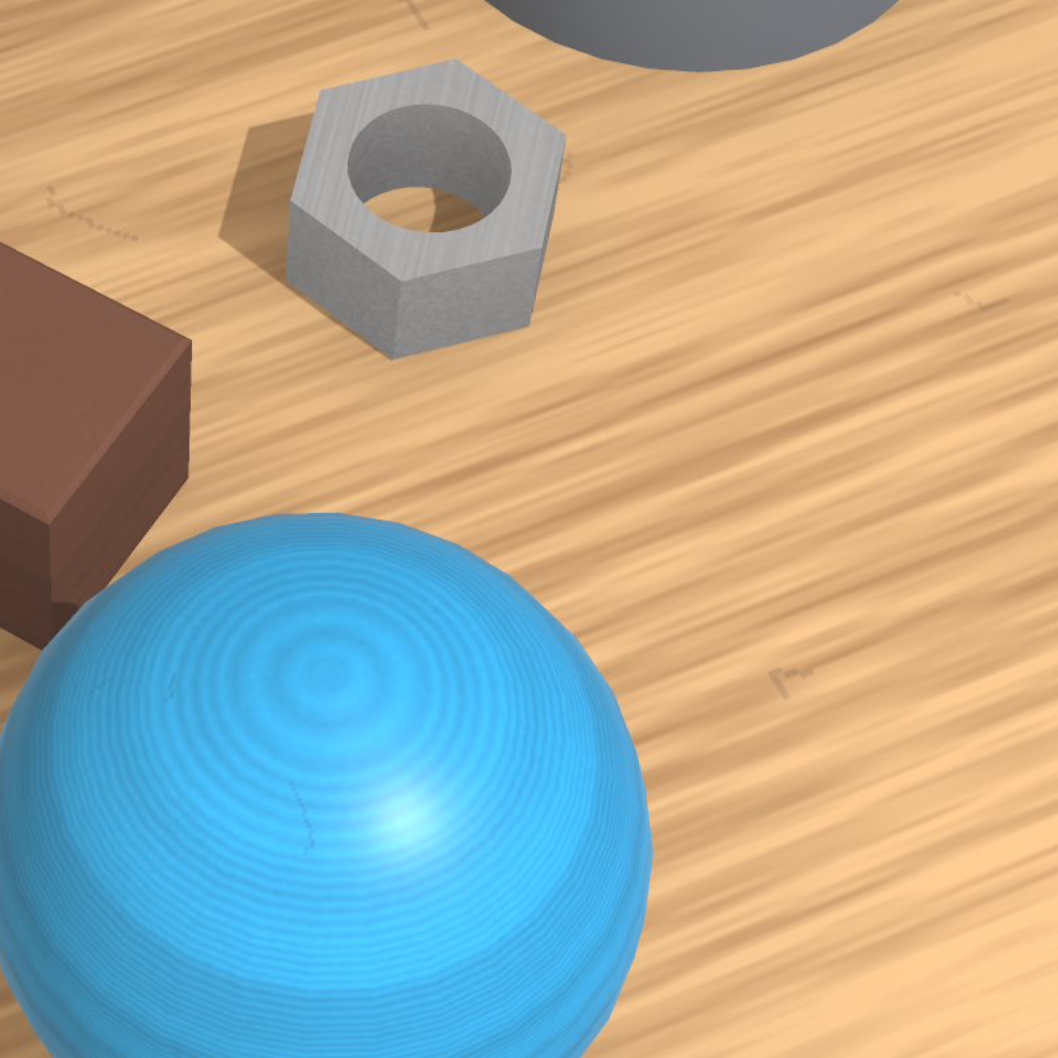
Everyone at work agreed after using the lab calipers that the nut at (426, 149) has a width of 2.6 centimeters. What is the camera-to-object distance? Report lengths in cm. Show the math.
Physical span ≈ 2.6 cm (as stated)
Opposite edges: (296, 181), (548, 236)
Span in the image = √((548 − 296)² + (236 − 181)²) = 258 px
Focal length ≈ 3600 px
Depth = focal length × physical span ÷ span in the image = 3600 × 2.6 ÷ 258 = 36.3 cm
